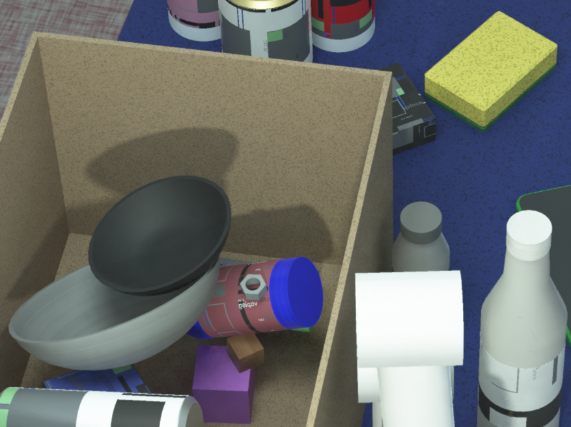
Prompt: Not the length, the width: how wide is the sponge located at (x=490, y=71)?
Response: 7 centimeters

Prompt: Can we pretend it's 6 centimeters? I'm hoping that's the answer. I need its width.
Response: 7 centimeters

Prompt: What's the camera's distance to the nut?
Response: 174 centimeters

